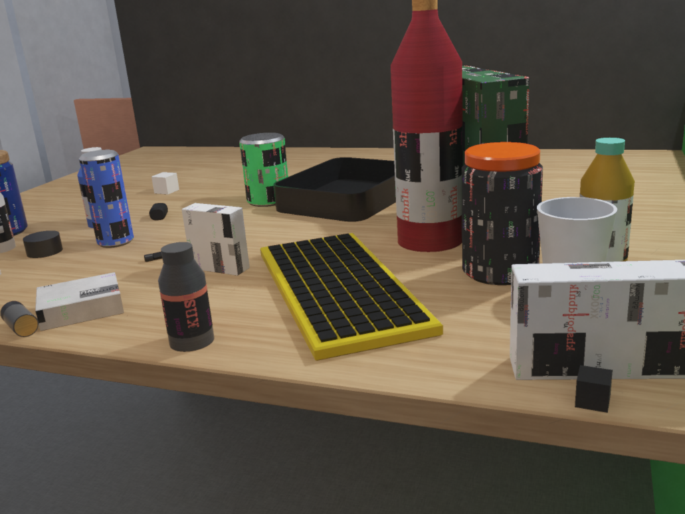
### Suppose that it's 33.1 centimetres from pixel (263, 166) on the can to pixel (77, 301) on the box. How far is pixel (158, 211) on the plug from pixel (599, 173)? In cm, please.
51

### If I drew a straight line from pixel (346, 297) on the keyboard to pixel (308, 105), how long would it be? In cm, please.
66.3

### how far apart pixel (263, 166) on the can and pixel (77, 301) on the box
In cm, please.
33.1

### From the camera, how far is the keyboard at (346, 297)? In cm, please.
55.7

